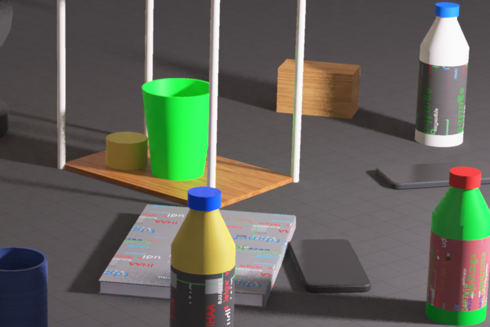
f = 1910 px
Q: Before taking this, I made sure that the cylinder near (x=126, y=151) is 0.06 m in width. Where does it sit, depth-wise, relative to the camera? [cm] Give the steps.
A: Real size = 6.0 cm (from the question)
Opposite edges: (106, 150), (147, 150)
Size in the image = 147 − 106 = 41 px
Depth = focal length × real size ÷ size in the image = 1910 × 6.0 ÷ 41 = 279.5 cm
